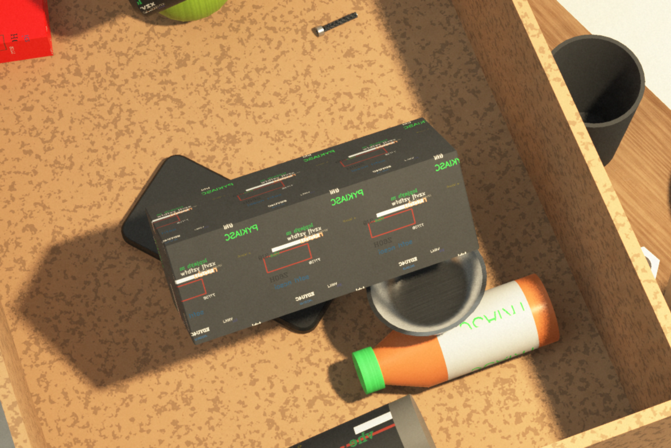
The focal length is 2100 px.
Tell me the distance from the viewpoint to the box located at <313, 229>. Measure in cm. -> roughly 134 centimeters
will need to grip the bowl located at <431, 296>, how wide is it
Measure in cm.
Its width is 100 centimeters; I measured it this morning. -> It looks closer to 8 centimeters, so I'd double-check that 100 centimeters.
